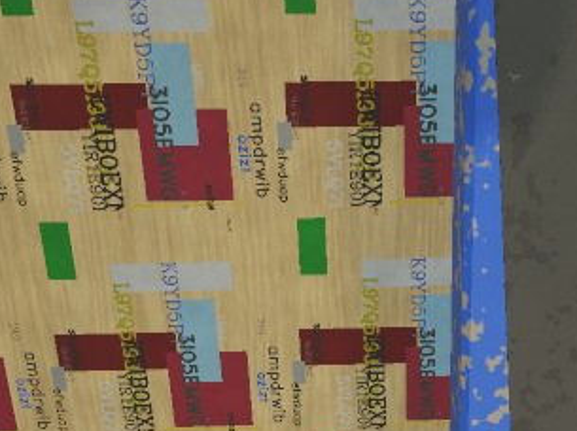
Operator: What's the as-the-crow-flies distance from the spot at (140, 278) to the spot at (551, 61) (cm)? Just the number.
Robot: 104.4
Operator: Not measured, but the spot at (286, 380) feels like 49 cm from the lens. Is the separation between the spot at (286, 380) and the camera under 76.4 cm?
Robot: no
